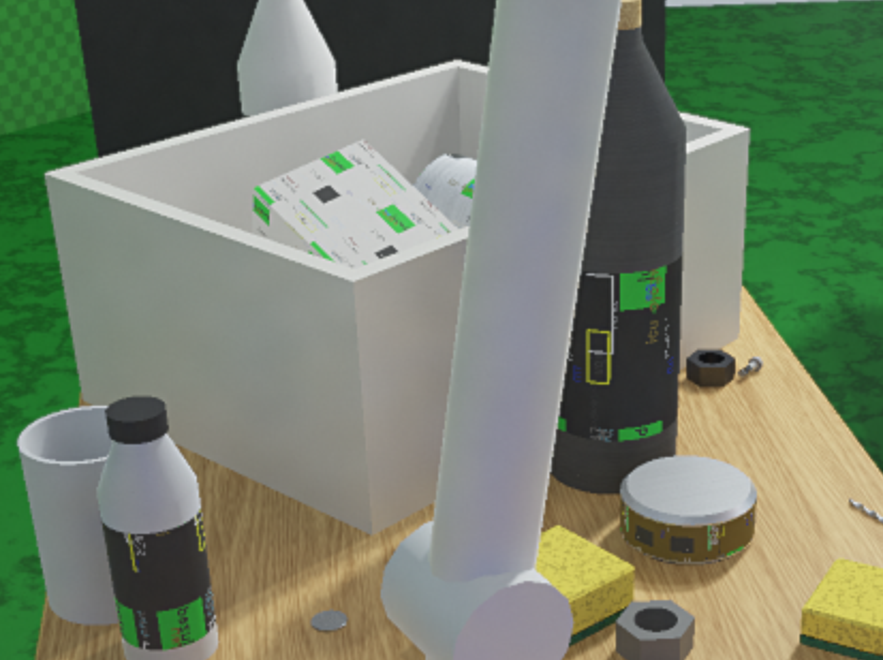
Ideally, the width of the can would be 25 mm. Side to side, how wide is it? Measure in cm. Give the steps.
Depth ≈ 98.6 cm
Edges: (621, 510), (755, 510)
Span in pixels = 755 − 621 = 134 px
Focal length ≈ 1610 px
True span = depth × span in pixels / focal length = 98.6 × 134 / 1610 = 8.2 cm
